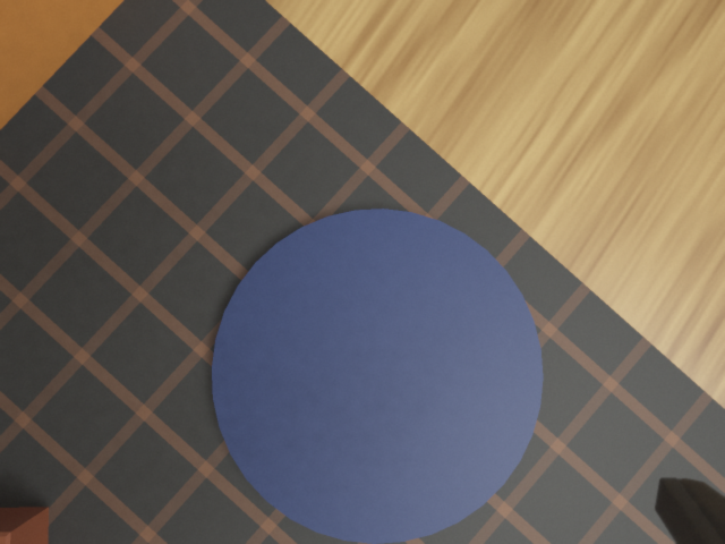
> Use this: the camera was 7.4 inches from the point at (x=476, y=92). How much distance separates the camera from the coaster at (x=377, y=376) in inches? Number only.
7
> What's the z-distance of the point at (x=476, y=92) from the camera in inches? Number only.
7.4
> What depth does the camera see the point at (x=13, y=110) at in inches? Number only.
7.1
